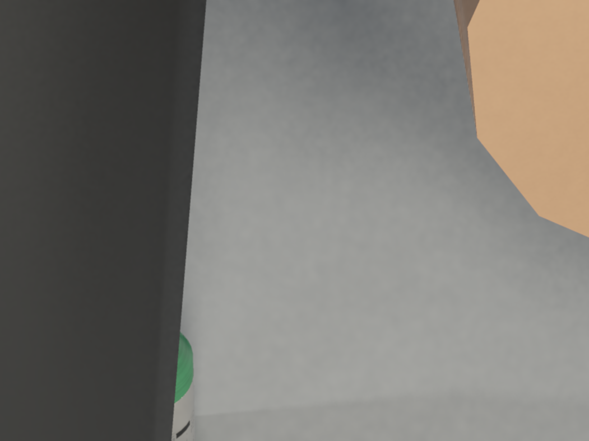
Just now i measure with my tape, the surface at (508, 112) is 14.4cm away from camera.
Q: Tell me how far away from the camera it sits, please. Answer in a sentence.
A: The surface at (508, 112) sits 14.4cm from the camera.
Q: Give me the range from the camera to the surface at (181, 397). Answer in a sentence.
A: The camera is separated from the surface at (181, 397) by 41.8cm.
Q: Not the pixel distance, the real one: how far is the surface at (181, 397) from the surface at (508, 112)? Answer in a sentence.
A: The distance from the surface at (181, 397) to the surface at (508, 112) is 29.6cm.
